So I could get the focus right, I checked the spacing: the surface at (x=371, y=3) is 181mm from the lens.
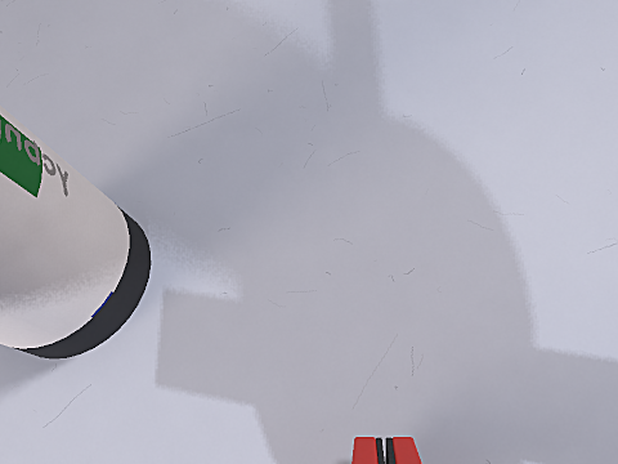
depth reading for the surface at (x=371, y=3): 181mm
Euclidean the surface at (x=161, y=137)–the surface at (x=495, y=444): 132mm
